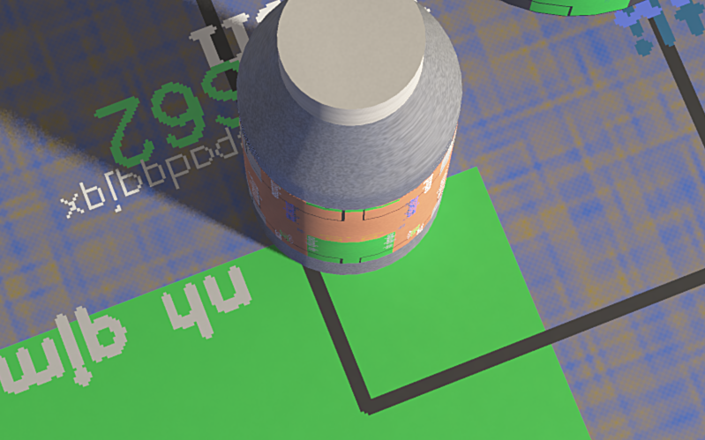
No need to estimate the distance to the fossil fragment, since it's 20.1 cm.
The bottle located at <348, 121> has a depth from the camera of 50.7 cm.
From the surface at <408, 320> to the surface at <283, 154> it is 9.9 cm.
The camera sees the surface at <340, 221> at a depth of 55.6 cm.
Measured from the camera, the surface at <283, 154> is 52.8 cm away.
